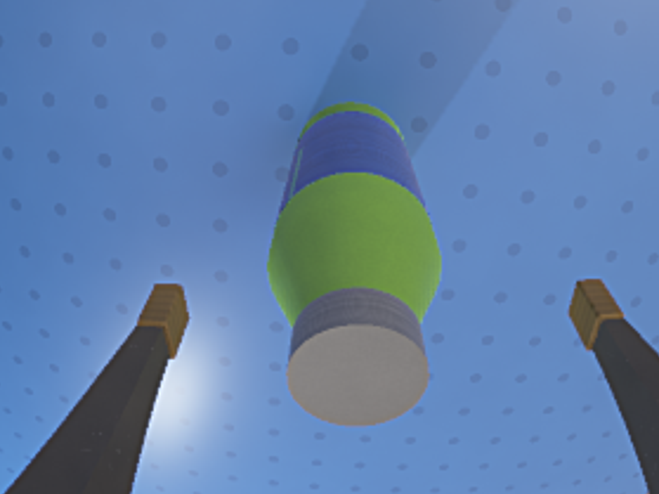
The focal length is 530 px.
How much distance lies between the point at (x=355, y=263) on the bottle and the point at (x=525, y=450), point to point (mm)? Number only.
283
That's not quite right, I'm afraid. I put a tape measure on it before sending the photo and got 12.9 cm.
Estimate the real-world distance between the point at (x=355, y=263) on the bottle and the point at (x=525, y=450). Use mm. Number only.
129
